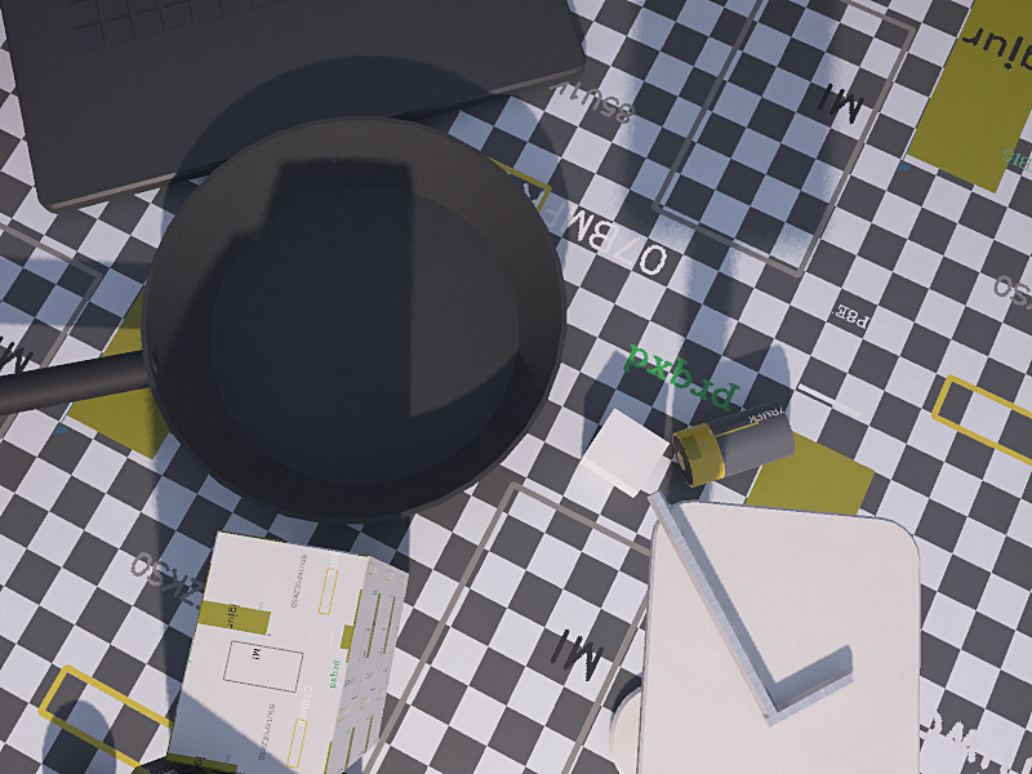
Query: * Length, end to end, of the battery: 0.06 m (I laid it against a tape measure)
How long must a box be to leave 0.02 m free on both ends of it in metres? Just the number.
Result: 0.1
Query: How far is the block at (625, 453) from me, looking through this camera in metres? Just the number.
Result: 0.54
